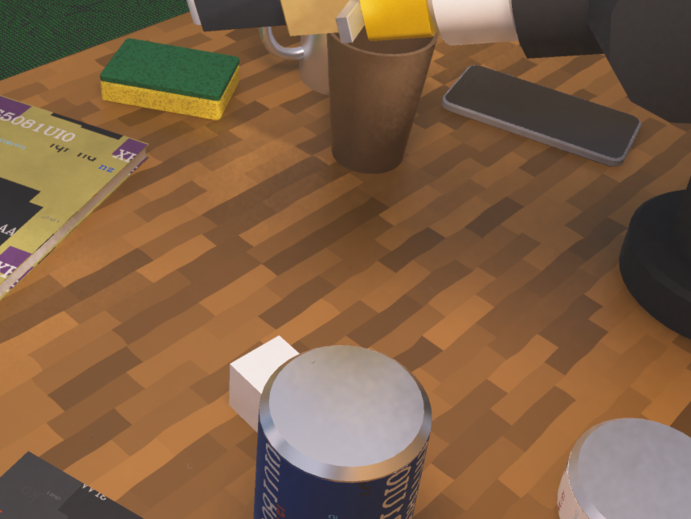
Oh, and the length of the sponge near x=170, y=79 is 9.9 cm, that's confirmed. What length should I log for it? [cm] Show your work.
Real size ≈ 9.9 cm (as stated)
There's nothing to calculate: the length is 9.9 cm.
